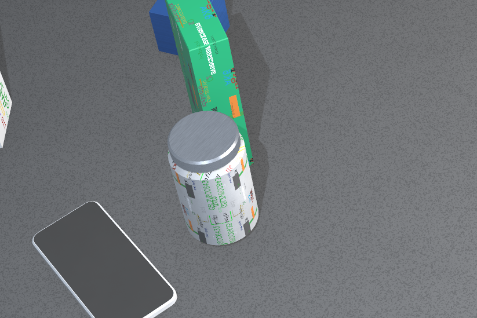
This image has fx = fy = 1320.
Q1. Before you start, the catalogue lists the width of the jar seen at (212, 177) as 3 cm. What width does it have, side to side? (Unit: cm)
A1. 3 cm

